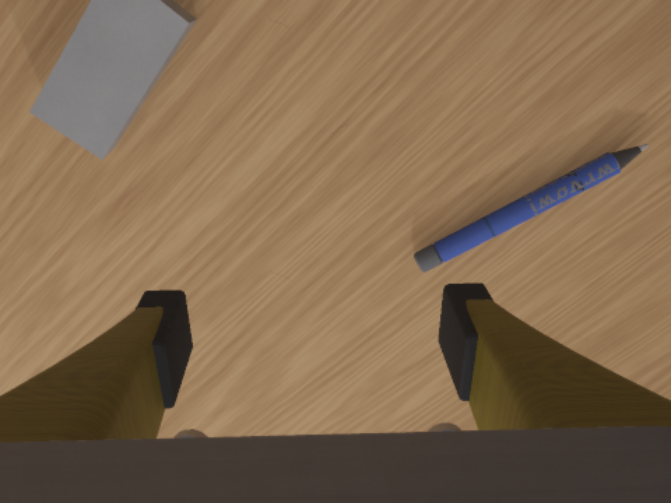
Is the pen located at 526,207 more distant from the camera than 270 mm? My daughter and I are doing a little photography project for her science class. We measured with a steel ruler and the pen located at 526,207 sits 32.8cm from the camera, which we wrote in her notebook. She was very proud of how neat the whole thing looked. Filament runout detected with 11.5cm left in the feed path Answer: Yes
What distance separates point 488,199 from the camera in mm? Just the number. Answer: 338
